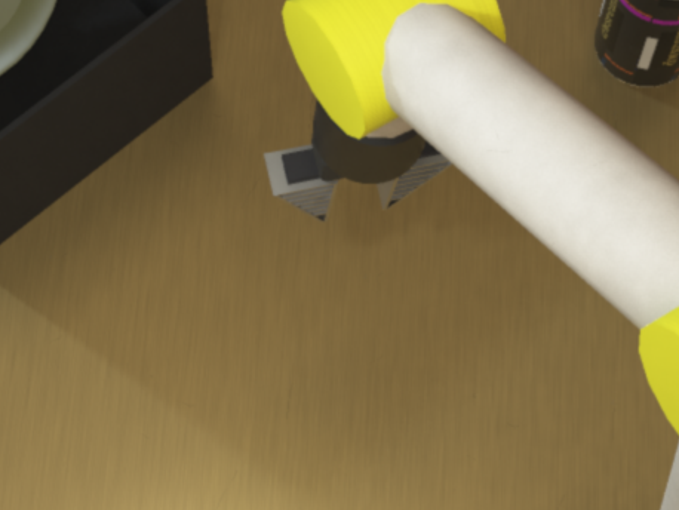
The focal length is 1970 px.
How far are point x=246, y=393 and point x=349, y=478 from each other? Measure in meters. Around 0.082 m, point to point.
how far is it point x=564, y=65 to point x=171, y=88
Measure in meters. My estimate is 0.259 m.
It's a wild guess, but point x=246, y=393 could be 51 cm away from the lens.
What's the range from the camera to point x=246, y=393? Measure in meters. 1.206 m from the camera.
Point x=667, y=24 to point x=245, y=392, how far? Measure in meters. 0.344 m
